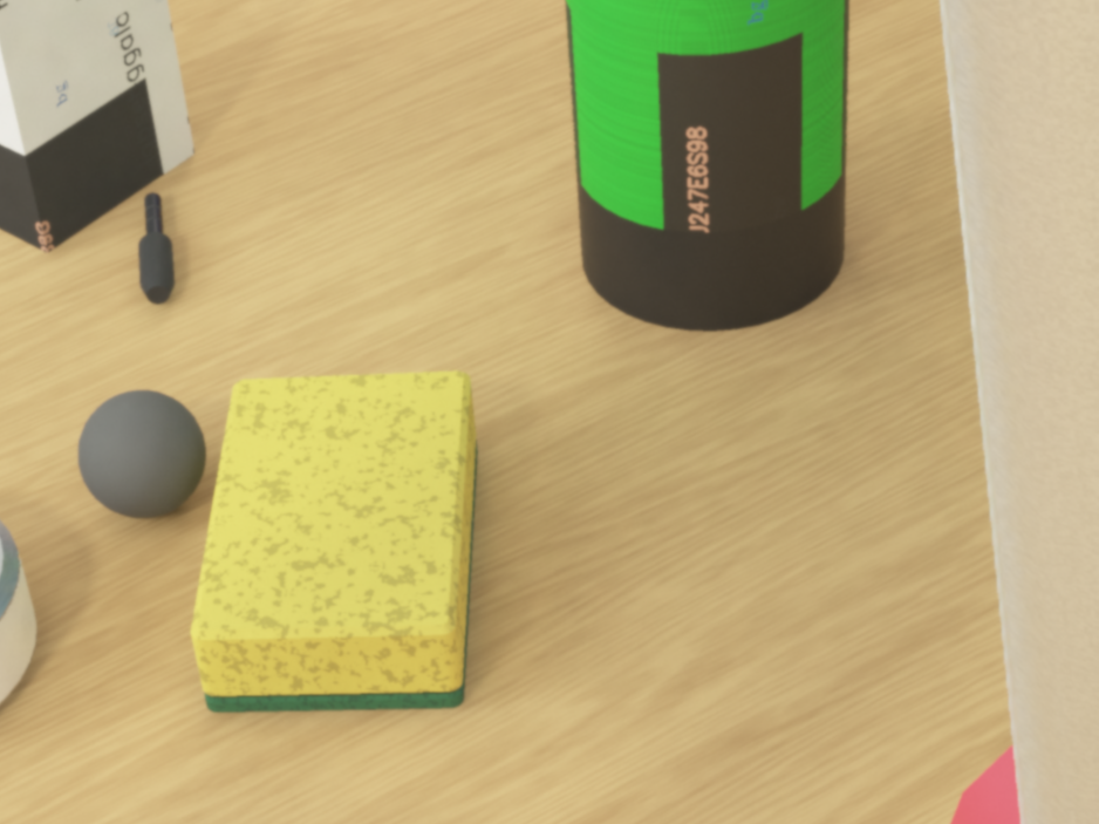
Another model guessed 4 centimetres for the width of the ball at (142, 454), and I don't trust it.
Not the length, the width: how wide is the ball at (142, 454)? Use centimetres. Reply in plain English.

It measures about 3.9 centimetres.

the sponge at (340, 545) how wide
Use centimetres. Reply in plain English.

Around 7.6 centimetres across.

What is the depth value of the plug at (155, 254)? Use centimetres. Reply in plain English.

87.3 centimetres from the camera.

